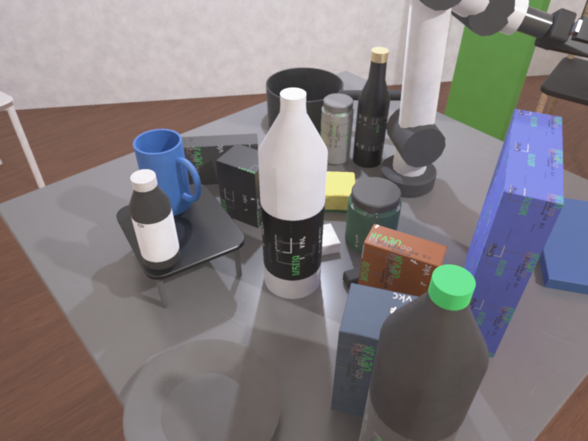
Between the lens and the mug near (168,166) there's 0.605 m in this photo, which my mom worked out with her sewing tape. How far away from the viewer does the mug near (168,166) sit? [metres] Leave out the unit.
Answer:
0.605
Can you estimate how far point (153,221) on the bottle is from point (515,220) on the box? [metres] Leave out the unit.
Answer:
0.361
